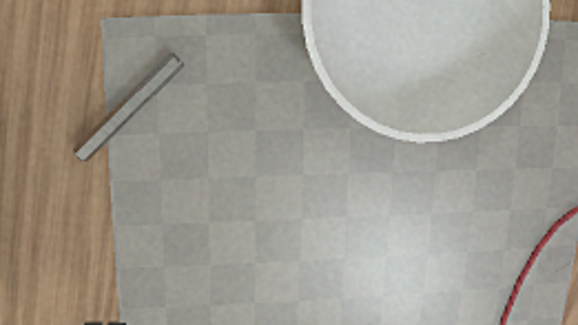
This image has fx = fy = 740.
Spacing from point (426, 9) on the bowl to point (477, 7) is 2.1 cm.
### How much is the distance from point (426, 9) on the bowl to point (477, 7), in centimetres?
2.1

